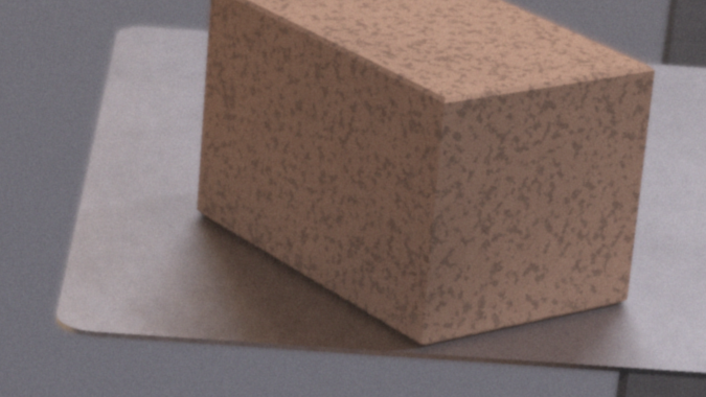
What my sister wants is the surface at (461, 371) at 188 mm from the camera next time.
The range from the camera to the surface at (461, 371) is 2380 mm.
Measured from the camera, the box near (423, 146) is 575 mm away.
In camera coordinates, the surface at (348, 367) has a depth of 2370 mm.
